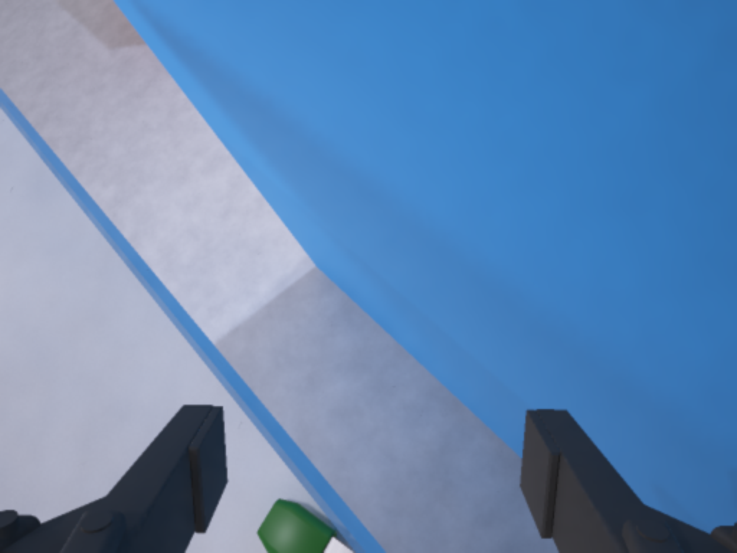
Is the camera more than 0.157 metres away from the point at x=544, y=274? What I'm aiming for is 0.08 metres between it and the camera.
Yes.
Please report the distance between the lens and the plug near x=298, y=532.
0.169 metres.
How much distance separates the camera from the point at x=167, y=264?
1.389 metres.
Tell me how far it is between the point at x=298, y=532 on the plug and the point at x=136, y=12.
0.591 metres.
